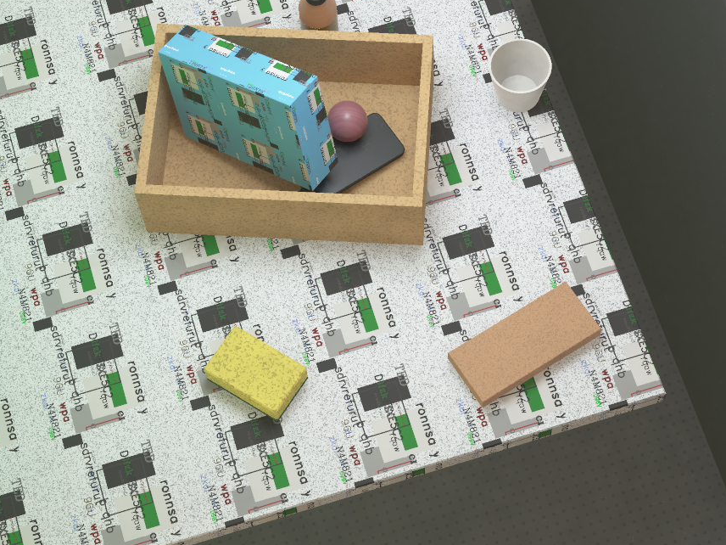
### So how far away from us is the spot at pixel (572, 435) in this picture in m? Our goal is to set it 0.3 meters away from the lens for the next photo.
3.46

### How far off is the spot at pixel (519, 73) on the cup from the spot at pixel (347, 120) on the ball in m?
0.27

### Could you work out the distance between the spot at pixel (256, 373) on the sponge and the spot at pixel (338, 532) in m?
0.95

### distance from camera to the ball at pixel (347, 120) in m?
2.62

